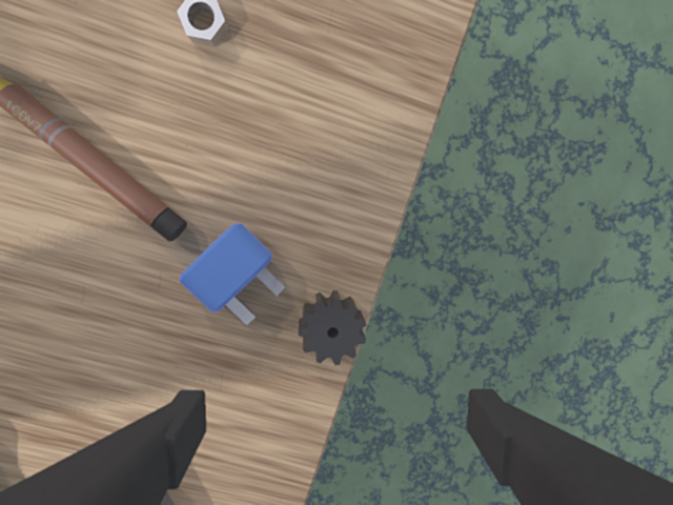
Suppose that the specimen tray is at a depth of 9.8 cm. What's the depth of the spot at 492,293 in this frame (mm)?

889mm

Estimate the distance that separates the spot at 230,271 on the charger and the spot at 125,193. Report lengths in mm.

65mm

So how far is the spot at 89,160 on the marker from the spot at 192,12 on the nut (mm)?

87mm

